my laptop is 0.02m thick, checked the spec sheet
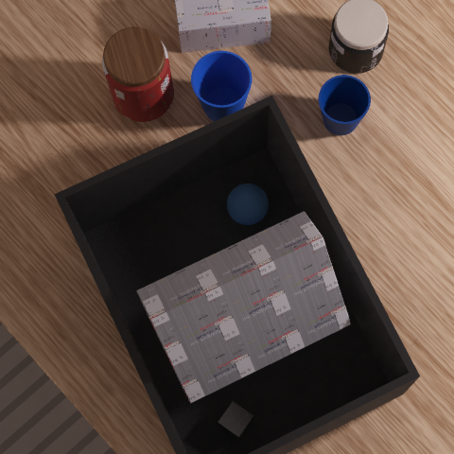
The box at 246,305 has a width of 0.22m.
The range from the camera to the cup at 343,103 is 1.69m.
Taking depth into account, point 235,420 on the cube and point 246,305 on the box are 0.22m apart.
